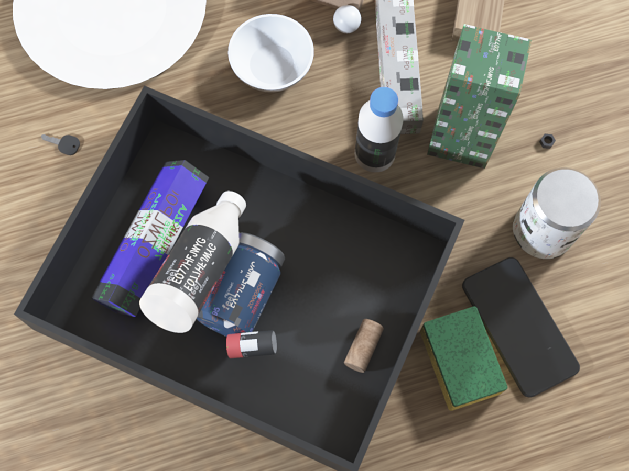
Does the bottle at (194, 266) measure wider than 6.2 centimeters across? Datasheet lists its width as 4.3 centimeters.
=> no
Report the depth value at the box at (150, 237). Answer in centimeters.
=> 77.3 centimeters
